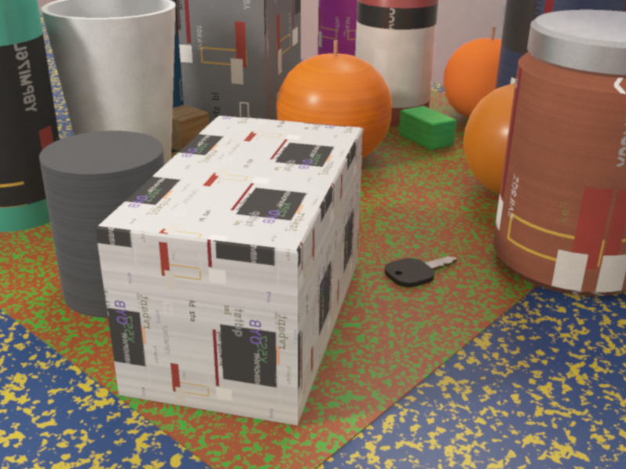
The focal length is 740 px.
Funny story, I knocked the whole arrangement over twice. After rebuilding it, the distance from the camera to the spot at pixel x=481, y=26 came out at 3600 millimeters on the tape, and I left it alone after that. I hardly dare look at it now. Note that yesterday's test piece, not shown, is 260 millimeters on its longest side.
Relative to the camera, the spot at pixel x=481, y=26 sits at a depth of 3600 millimeters.
